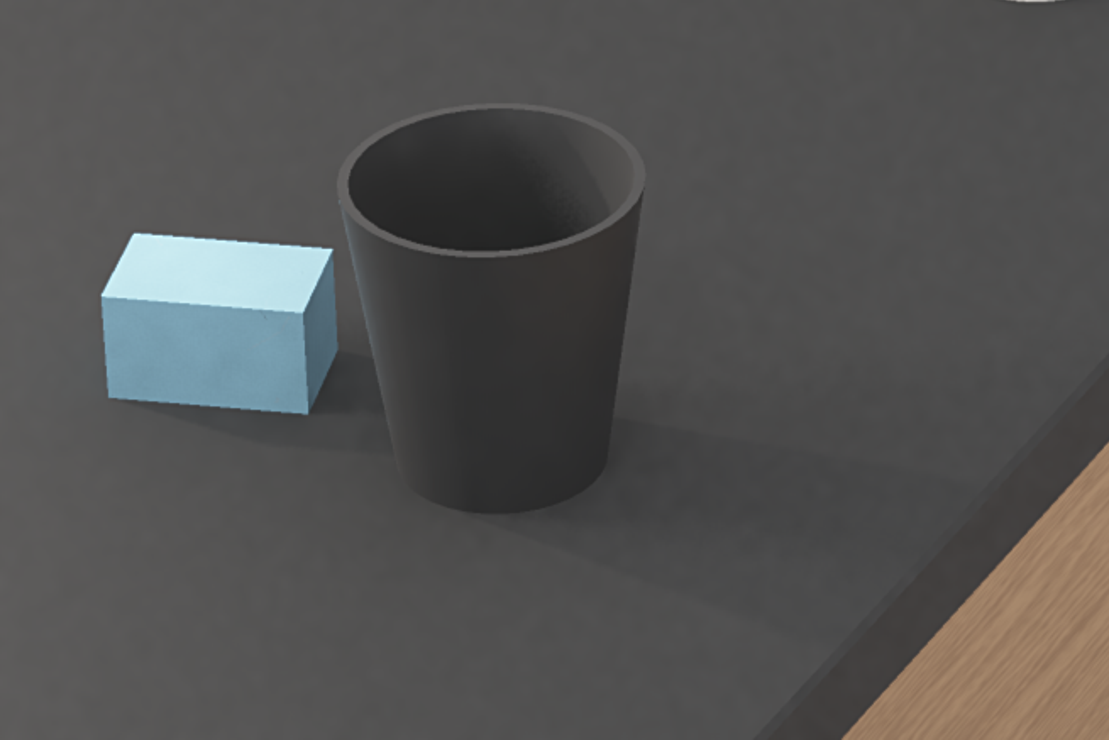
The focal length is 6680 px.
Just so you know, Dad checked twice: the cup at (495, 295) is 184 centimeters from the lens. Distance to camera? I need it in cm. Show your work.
Depth = 184.0 cm (from the question)
No estimate is needed, so the answer is 184.0 cm.
